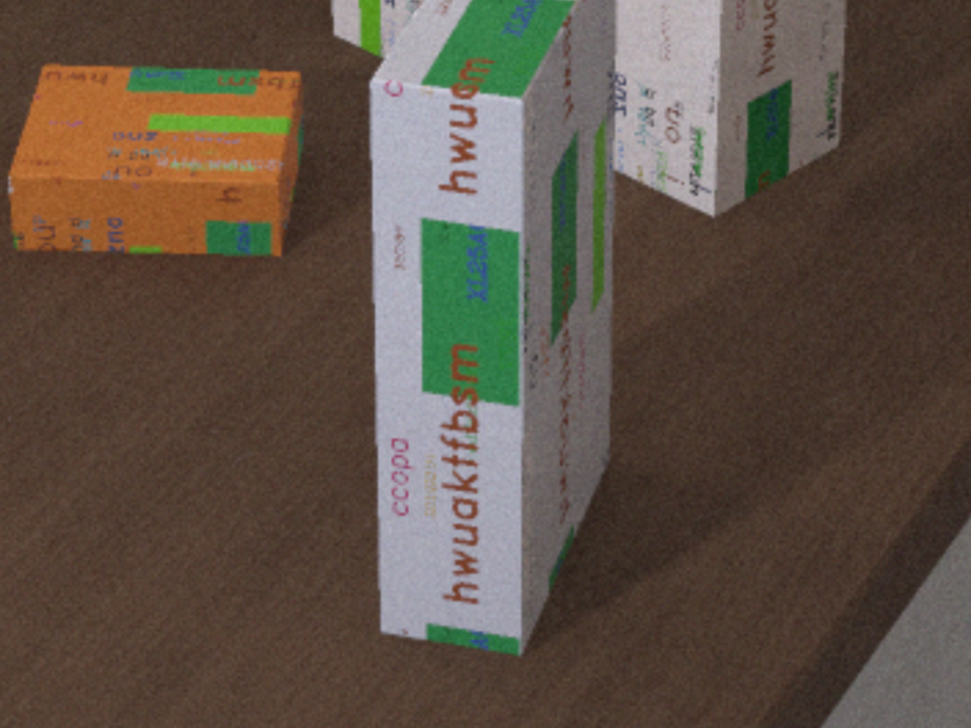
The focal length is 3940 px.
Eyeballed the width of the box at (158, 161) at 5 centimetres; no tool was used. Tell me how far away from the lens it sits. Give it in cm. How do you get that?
Real size ≈ 8.5 cm
Endpoints: (18, 156), (296, 164)
Size in the image = √((296 - 18)² + (164 - 156)²) = 278 px
Depth = focal length × real size / size in the image = 3940 × 8.5 / 278 = 120.5 cm
